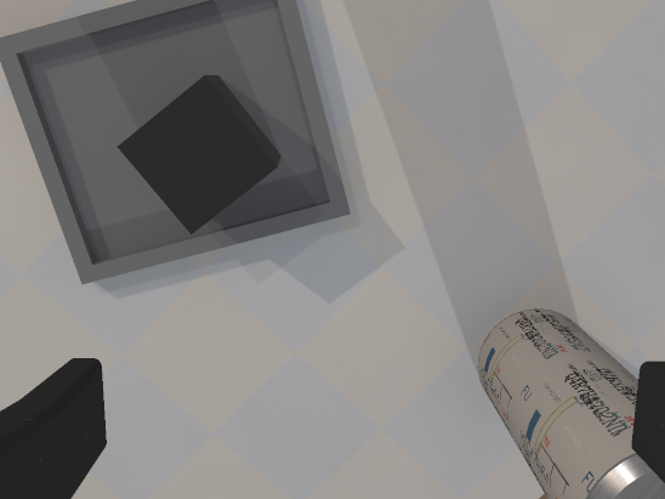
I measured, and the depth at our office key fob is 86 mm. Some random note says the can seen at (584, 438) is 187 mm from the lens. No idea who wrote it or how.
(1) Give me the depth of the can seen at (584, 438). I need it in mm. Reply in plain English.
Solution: 223 mm from the camera.
